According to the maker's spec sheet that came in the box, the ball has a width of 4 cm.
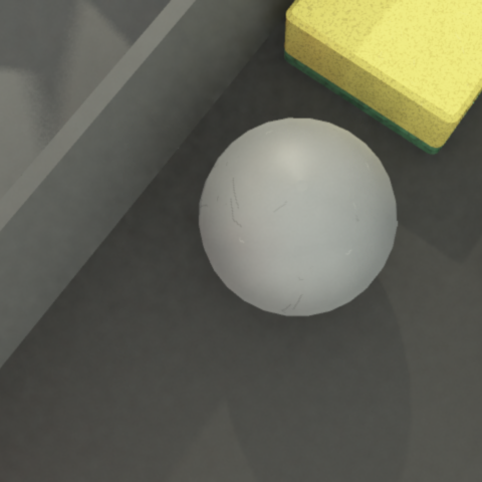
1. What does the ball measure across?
Edge to edge, the ball spans 4 cm.
